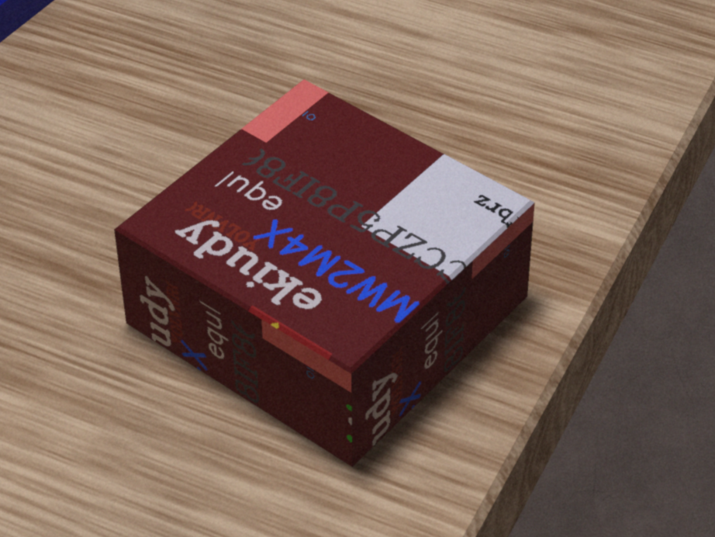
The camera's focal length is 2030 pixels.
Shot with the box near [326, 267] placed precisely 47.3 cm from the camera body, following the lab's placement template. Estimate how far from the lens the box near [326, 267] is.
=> 47.3 cm
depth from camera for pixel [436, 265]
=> 47.3 cm
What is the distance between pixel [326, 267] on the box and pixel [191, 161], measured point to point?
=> 9 cm
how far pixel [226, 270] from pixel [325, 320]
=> 2.8 cm
